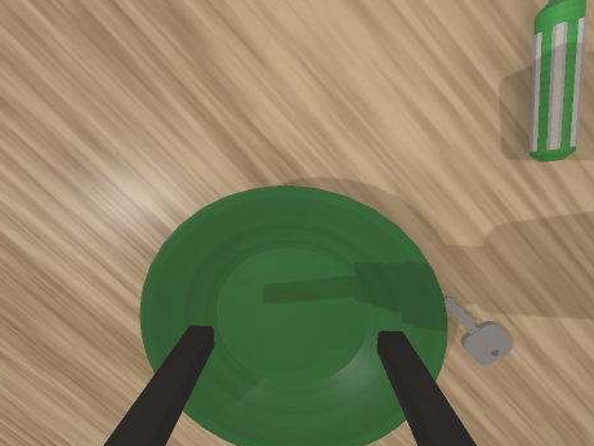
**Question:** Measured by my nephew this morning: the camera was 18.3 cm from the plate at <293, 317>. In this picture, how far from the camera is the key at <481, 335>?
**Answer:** approximately 17.8 cm

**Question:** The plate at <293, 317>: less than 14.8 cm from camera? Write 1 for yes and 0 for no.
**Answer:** 0

